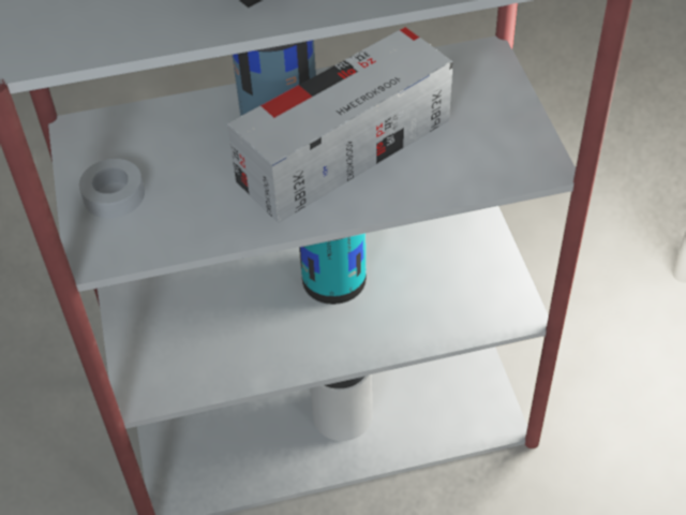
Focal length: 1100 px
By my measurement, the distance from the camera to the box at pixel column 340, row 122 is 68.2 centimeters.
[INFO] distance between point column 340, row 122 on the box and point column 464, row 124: 11.2 centimeters
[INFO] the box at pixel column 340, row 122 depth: 68.2 centimeters
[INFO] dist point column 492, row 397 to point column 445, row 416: 4.8 centimeters
